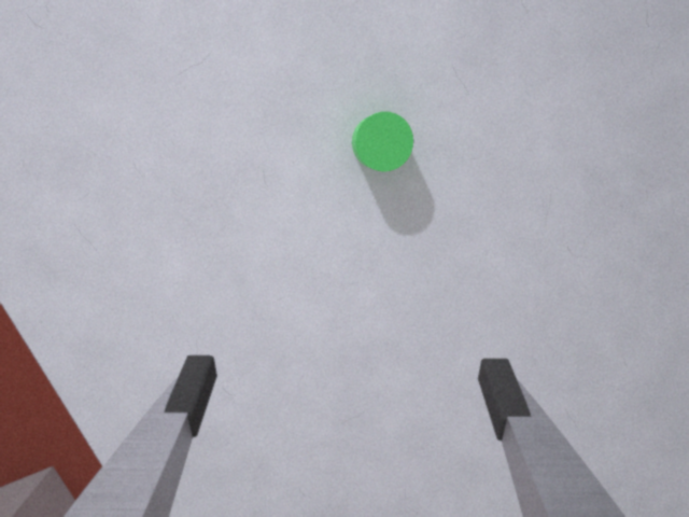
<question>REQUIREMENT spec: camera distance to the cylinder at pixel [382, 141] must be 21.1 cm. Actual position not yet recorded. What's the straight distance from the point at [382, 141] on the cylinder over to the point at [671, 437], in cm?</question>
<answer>Approx. 45 cm.</answer>
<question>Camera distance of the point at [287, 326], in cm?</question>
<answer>Approx. 46.4 cm.</answer>
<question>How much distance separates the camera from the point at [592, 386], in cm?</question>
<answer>Approx. 49.9 cm.</answer>
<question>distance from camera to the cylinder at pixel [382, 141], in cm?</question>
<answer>Approx. 38.8 cm.</answer>
